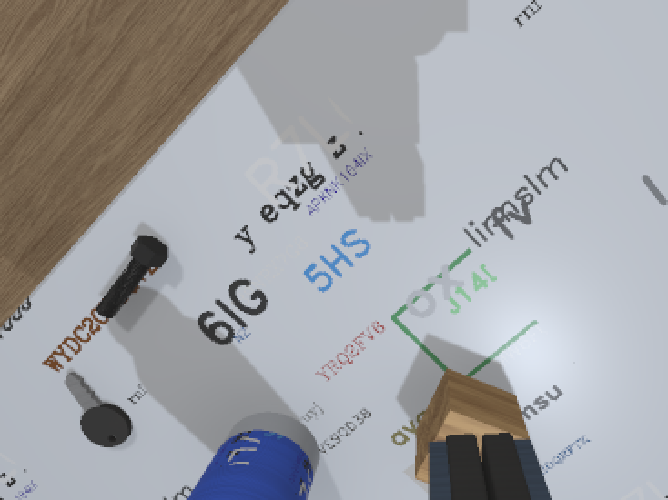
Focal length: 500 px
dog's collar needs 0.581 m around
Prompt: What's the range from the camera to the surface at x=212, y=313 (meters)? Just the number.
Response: 0.239

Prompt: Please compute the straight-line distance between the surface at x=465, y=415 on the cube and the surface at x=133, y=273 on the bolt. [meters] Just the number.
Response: 0.149

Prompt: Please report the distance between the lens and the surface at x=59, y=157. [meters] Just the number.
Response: 0.896

